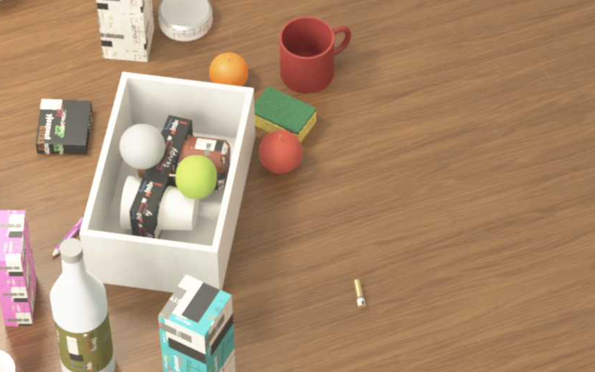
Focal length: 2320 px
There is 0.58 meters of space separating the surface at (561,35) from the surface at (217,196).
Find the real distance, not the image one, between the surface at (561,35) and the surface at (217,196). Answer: The direct distance between the surface at (561,35) and the surface at (217,196) works out to 0.58 meters.
